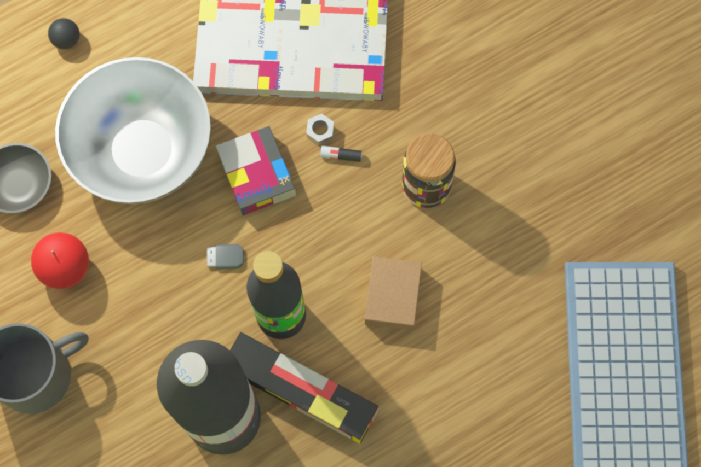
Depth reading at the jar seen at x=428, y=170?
5.1 ft
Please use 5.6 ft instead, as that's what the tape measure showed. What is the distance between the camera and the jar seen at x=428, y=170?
5.6 ft
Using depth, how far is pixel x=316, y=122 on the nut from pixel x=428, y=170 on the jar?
0.7 ft
